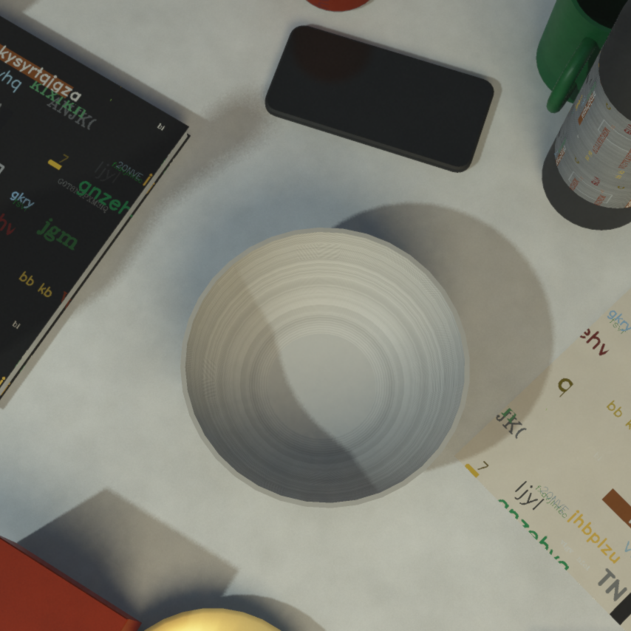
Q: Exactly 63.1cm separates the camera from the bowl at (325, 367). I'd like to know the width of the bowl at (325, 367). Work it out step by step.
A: Distance from the camera ≈ 63.1 cm, as given
Opposite edges: (224, 266), (426, 469)
Apparent size = √((426 - 224)² + (469 - 266)²) = 286 px
Focal length ≈ 1150 px
Physical size = distance from the camera · apparent size / focal length = 63.1 · 286 / 1150 = 15.7 cm
